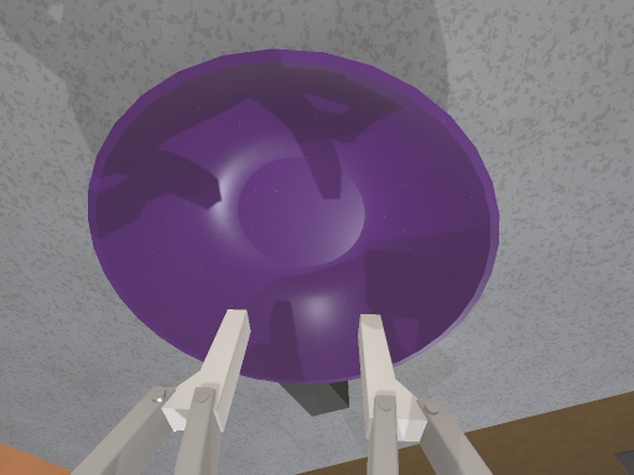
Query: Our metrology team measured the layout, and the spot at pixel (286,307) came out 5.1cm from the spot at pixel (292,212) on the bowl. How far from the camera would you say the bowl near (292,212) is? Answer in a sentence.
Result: Measured from the camera, the bowl near (292,212) is 14.2cm away.
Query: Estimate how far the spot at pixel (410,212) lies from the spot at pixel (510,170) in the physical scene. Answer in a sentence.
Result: The spot at pixel (510,170) and the spot at pixel (410,212) are 4.5cm apart.
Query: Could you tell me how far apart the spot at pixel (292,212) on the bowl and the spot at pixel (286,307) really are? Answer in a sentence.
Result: A string stretched from the spot at pixel (292,212) on the bowl to the spot at pixel (286,307) would measure 5.1cm.
